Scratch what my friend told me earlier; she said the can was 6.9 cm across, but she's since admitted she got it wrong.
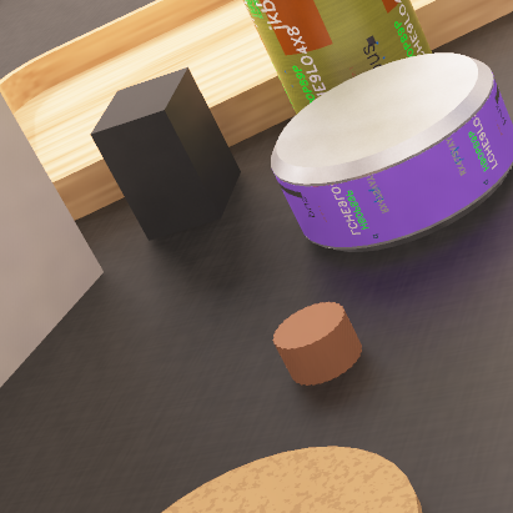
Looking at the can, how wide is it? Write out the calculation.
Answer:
Distance ≈ 53.9 cm
Opposite edges: (289, 205), (504, 101)
Size in pixels = sqrt((504 - 289)^2 + (205 - 101)^2) = 239 px
Focal length ≈ 1550 px
Actual size = distance * size in pixels / focal length = 53.9 * 239 / 1550 = 8.3 cm
